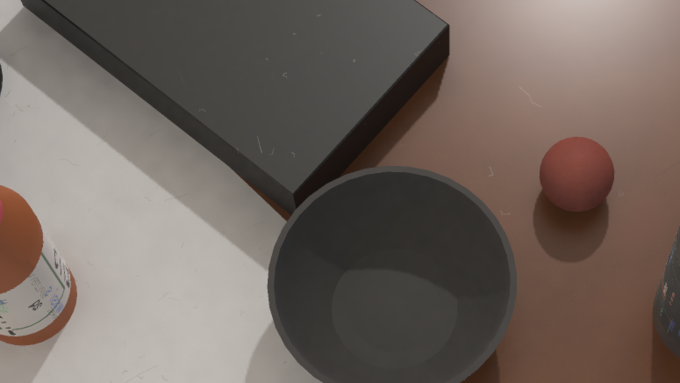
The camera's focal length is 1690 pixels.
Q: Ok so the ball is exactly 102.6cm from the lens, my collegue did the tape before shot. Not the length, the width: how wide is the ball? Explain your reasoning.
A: Depth = 102.6 cm (your figure)
Opposite edges: (540, 174), (613, 174)
Size in pixels = 613 - 540 = 73 px
Real size = depth * size in pixels / focal length = 102.6 * 73 / 1690 = 4.4 cm
